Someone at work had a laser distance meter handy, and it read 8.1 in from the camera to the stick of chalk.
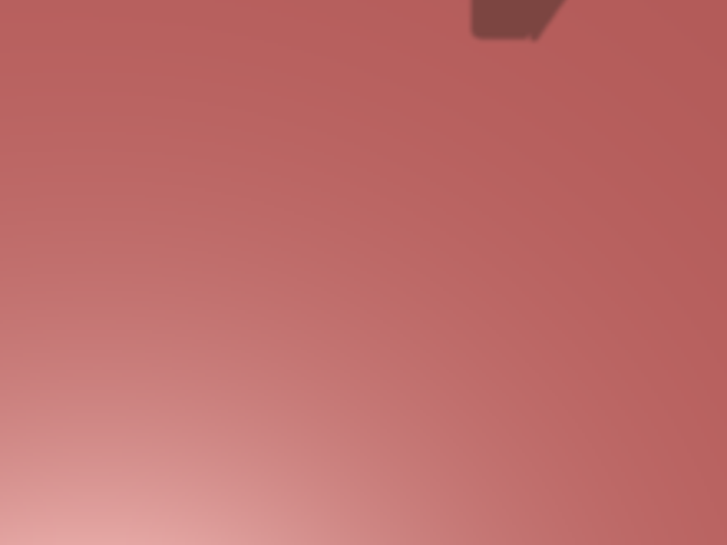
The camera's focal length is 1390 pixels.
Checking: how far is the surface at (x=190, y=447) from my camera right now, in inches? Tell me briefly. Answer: It's about 14.2 in away.
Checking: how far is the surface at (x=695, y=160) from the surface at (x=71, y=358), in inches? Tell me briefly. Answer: Approximately 6.5 in.
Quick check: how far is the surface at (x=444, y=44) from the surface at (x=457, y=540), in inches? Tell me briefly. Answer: Approximately 4.9 in.
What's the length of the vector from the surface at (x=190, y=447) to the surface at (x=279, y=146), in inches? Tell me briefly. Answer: They're about 3.1 in apart.
